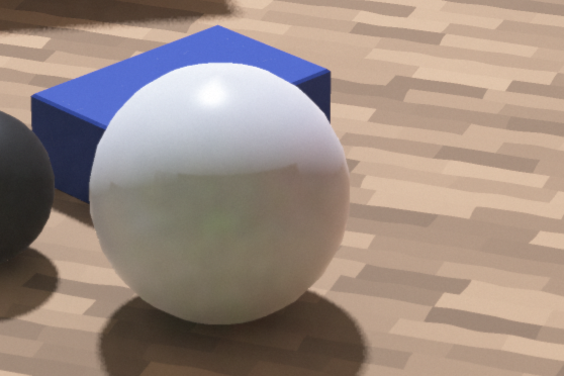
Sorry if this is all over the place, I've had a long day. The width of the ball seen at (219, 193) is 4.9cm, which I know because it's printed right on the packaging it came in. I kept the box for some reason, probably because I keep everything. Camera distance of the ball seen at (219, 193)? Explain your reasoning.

Real size ≈ 4.9 cm (from the question)
Edge pixels: (127, 285), (312, 101)
Size in the image = √((312 − 127)² + (285 − 101)²) = 261 px
Focal length ≈ 3440 px
Distance = focal length × real size / size in the image = 3440 × 4.9 / 261 = 64.6 cm
